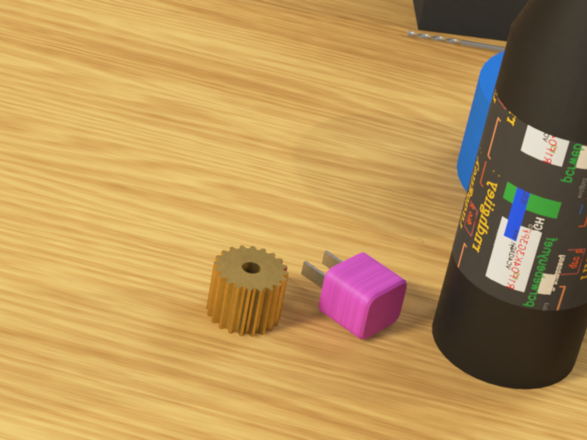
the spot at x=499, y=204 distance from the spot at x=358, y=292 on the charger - 2.8 inches
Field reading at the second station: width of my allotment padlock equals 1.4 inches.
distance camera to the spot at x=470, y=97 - 33.4 inches
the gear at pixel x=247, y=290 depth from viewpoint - 25.6 inches
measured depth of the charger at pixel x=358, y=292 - 26.1 inches
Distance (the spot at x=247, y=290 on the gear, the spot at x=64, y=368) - 3 inches
